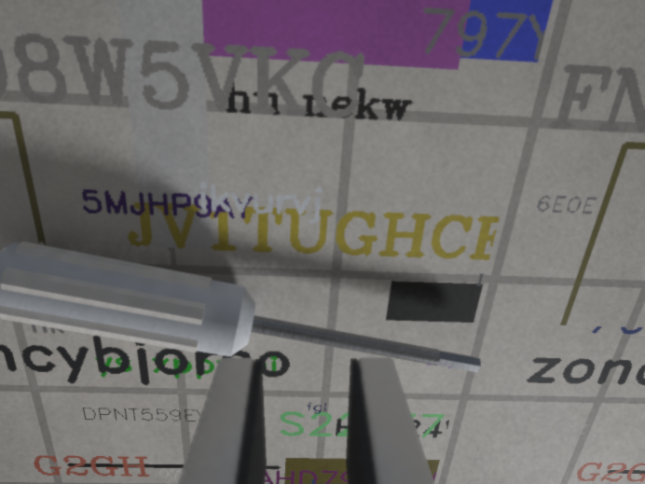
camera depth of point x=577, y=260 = 4.7 inches.
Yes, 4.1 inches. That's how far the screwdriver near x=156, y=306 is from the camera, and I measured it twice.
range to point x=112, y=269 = 4.2 inches.
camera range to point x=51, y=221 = 4.4 inches.
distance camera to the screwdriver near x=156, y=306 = 4.1 inches.
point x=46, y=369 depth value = 5.1 inches.
